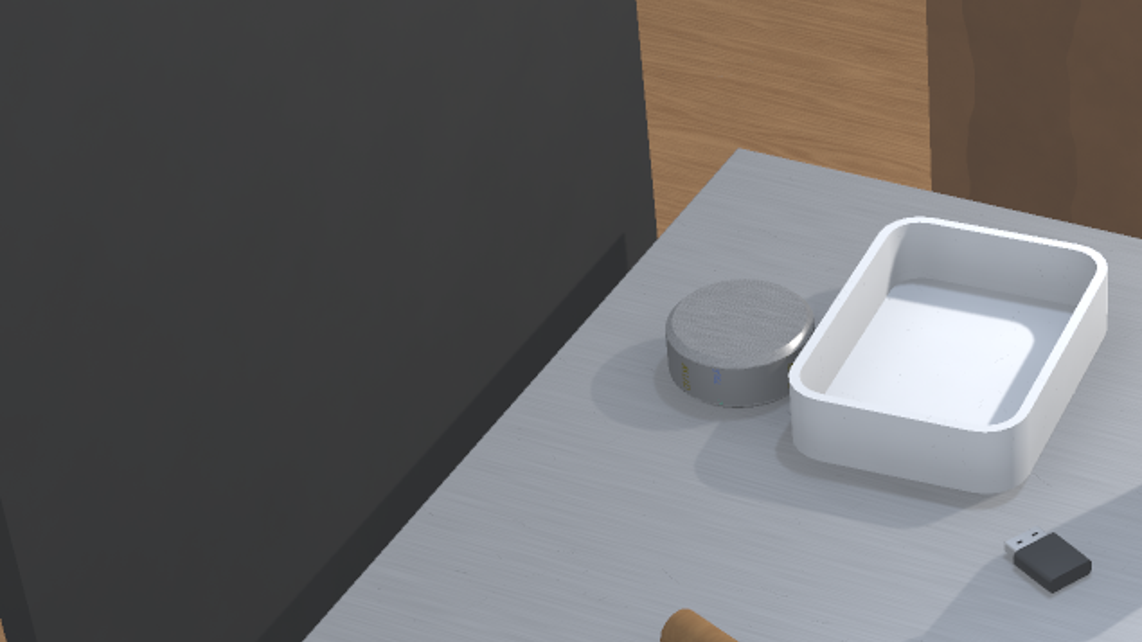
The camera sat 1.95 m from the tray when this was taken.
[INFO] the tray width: 0.15 m
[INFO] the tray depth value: 1.95 m
